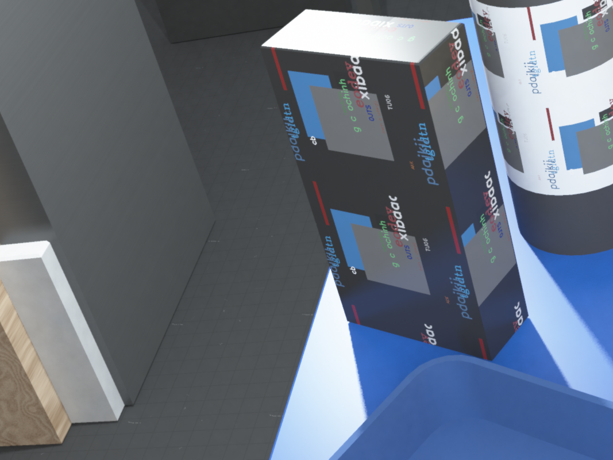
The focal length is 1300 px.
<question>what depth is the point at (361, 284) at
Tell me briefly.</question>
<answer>The point at (361, 284) is at a depth of 26.7 in.</answer>
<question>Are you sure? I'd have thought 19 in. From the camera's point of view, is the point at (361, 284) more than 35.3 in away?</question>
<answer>No</answer>
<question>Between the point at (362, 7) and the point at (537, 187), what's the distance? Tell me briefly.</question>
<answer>Straight-line distance, the point at (362, 7) to the point at (537, 187): 79 in.</answer>
